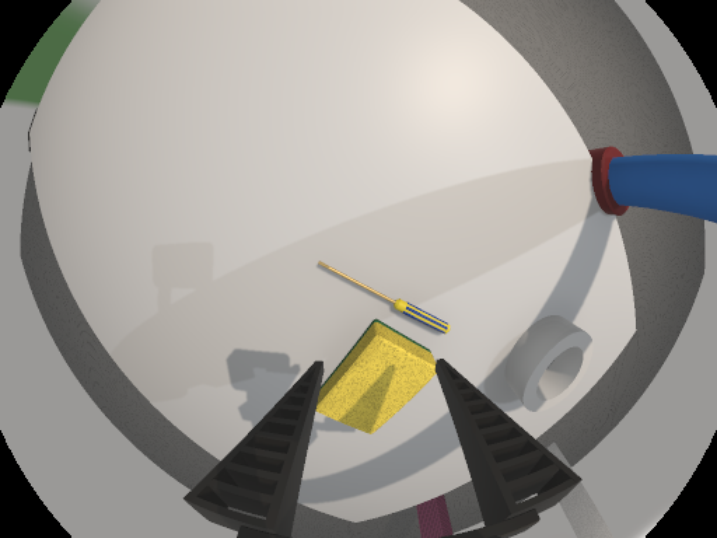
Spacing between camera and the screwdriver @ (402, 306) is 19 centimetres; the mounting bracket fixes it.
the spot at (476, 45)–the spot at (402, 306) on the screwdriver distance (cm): 25.5
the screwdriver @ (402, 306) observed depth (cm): 19
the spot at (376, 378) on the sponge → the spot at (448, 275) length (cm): 10.3
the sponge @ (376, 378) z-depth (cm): 18.2
